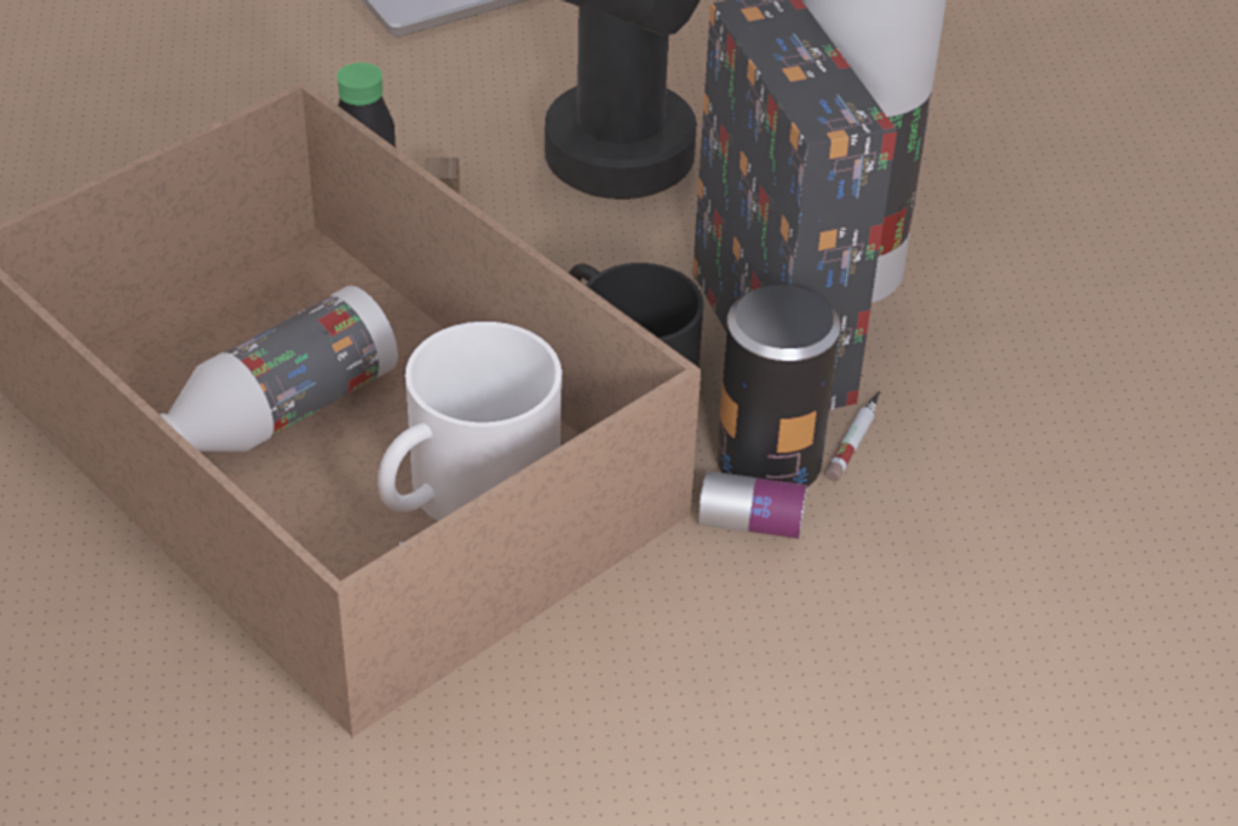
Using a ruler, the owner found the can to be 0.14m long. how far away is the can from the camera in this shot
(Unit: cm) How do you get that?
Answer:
Real size = 14.0 cm (given)
Opposite edges: (763, 478), (788, 286)
Size in the image = √((788 - 763)² + (478 - 286)²) = 194 px
Focal length ≈ 2130 px
Distance from the camera = focal length · real size / size in the image = 2130 · 14.0 / 194 = 153.7 cm
